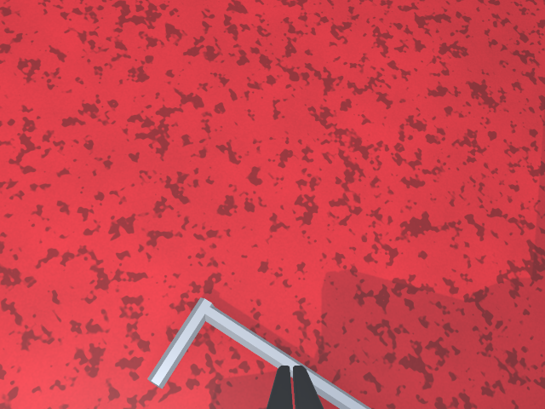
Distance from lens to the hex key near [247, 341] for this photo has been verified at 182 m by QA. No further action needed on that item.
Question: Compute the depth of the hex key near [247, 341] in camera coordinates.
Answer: Roughly 182mm. The 182 m figure must have the wrong number or unit.

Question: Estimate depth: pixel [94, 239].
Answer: Around 187mm

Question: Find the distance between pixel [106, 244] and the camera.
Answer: Around 188mm

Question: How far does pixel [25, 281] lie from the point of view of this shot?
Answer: Around 179mm

